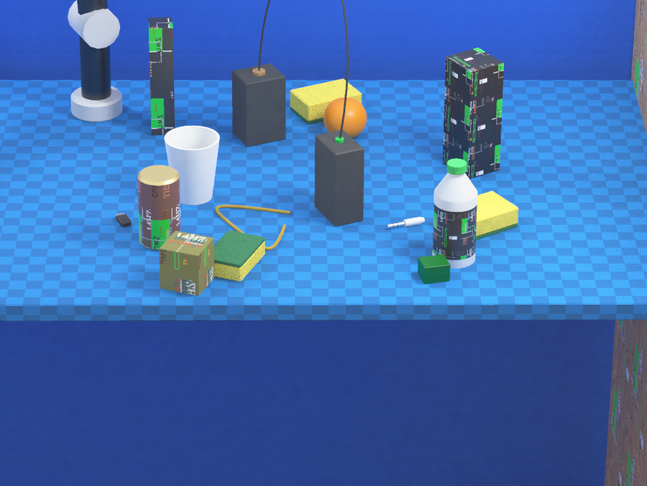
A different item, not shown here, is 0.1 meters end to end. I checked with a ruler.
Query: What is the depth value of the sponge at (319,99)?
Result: 4.8 meters
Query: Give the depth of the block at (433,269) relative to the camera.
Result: 4.3 meters
